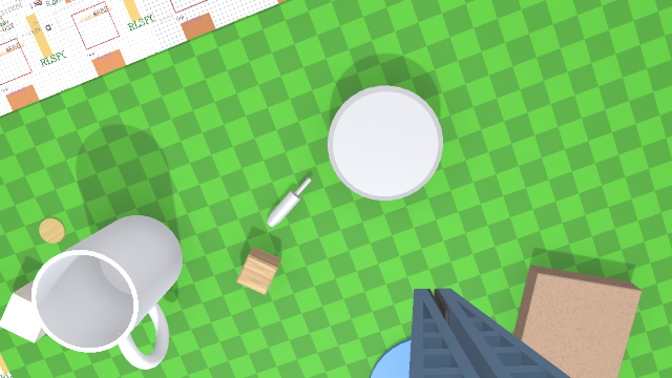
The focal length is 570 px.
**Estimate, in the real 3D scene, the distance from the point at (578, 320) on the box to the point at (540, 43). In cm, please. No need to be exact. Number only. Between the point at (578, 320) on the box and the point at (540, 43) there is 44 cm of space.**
44

